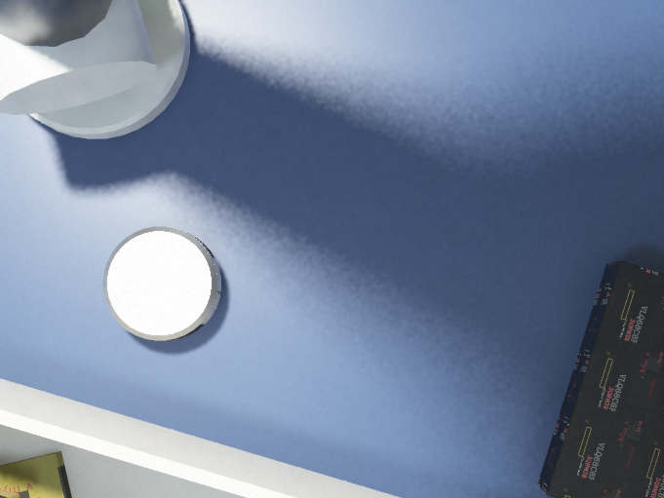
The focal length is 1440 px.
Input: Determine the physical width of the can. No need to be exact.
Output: It's about 9 centimetres across.
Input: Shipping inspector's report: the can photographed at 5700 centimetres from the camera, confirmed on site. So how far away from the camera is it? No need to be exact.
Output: 5700 centimetres can't be right. It looks like about 106 centimetres.
